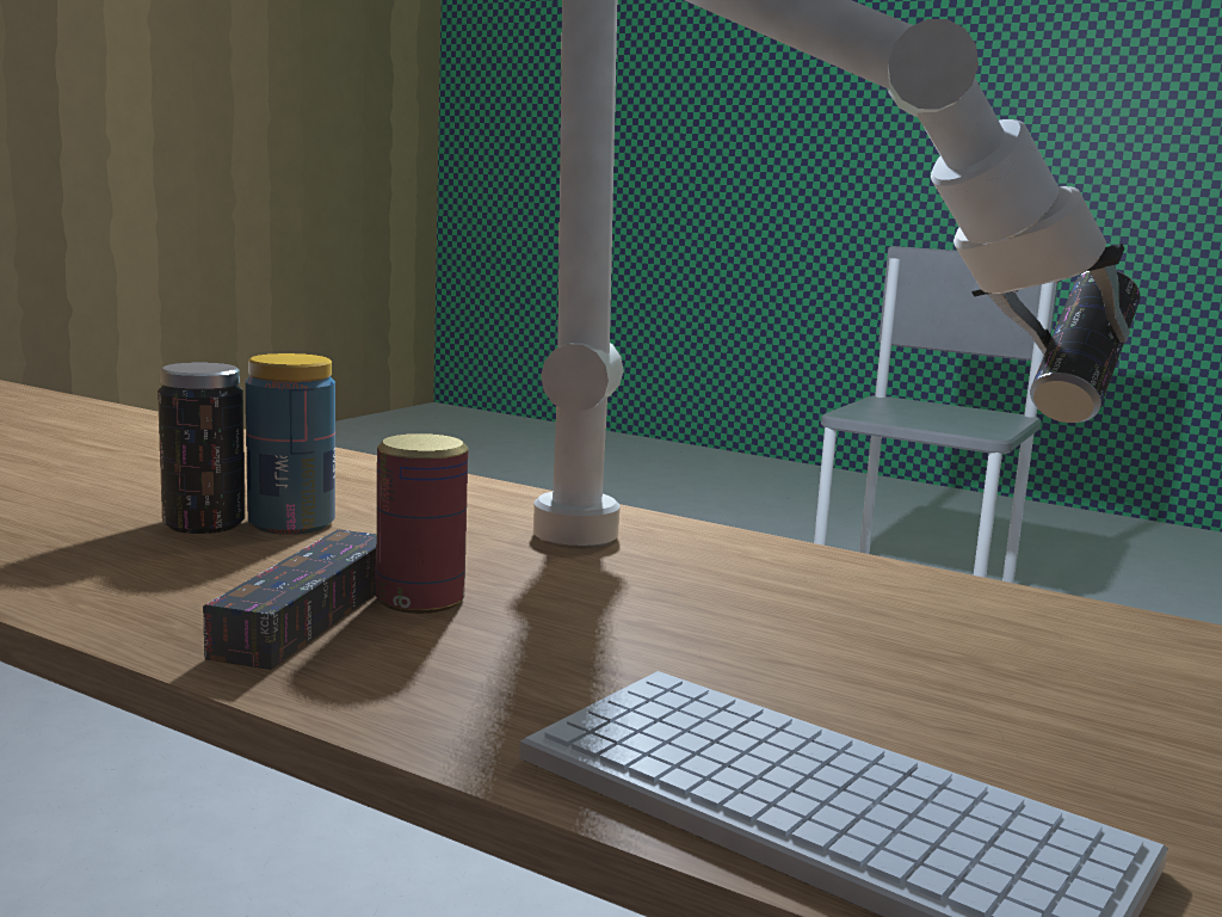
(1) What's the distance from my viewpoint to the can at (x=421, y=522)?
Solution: It's about 82.2 cm away.
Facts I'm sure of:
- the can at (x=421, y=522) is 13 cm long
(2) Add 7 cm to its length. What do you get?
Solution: That would be 20 cm.
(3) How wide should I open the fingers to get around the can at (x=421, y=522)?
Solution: 6.4 cm wide.
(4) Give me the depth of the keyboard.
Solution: The depth is 56.3 cm.
